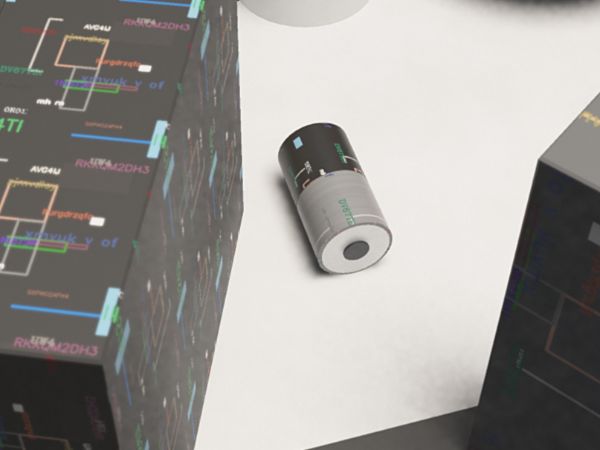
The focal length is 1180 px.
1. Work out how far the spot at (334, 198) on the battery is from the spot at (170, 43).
6.1in
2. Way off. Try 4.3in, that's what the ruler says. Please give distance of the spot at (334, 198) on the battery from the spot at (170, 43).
4.3in
